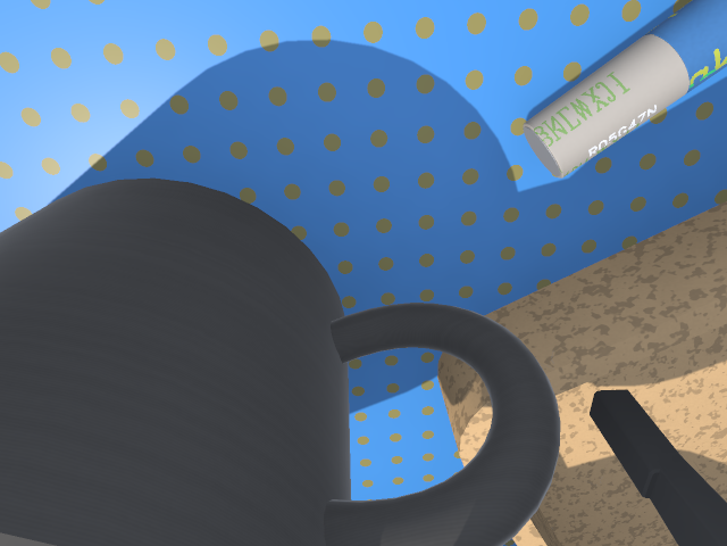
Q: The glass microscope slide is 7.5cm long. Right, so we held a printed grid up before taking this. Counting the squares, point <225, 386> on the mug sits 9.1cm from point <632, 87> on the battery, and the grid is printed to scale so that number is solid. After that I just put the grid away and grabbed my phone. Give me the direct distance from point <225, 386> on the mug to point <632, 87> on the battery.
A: Based on your figure, 9.1cm.
